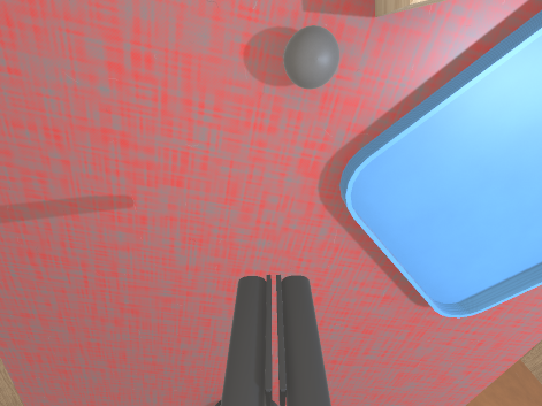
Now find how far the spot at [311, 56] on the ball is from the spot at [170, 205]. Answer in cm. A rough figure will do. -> 14 centimetres.
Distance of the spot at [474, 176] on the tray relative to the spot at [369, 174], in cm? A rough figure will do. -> 8 centimetres.
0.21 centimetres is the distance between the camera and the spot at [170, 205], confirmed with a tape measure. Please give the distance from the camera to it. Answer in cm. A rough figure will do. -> 0.21 centimetres can't be right. It looks like about 20 centimetres.
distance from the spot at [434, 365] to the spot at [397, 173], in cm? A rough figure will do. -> 27 centimetres.
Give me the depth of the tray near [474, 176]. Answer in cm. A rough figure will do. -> 19 centimetres.
